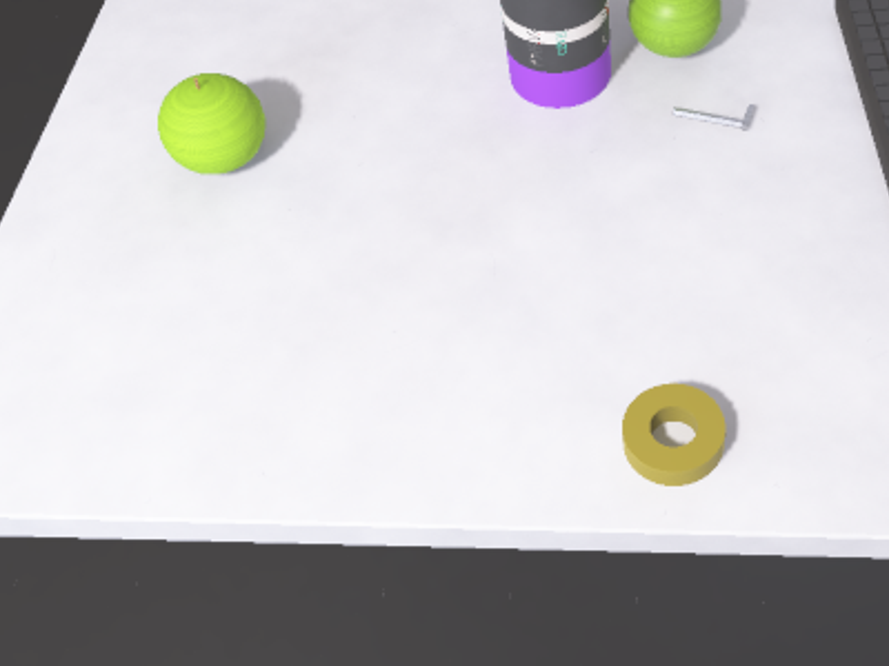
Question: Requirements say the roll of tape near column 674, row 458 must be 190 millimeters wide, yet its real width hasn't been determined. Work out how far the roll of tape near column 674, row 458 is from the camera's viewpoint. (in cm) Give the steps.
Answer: Real size ≈ 6.6 cm
Edge pixels: (623, 435), (723, 435)
Size in the image = 723 − 623 = 100 px
Focal length ≈ 1300 px
Distance from the camera = focal length × real size ÷ size in the image = 1300 × 6.6 ÷ 100 = 85.8 cm
